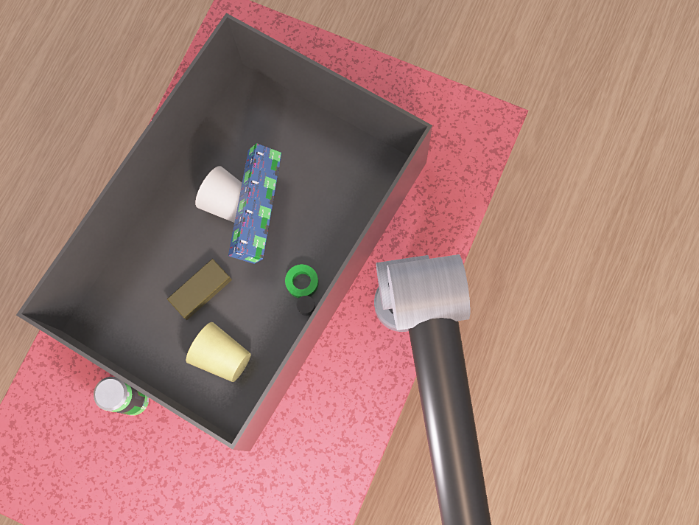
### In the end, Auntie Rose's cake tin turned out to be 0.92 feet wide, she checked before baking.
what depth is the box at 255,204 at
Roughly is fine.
5 feet.

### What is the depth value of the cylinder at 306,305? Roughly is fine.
5 feet.

